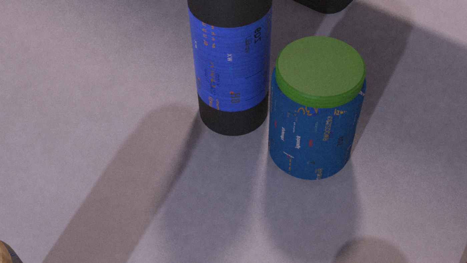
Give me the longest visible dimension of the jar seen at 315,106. 13.9 cm
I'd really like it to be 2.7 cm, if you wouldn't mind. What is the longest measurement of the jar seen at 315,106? 13.9 cm
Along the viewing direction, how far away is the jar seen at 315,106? 45.7 cm
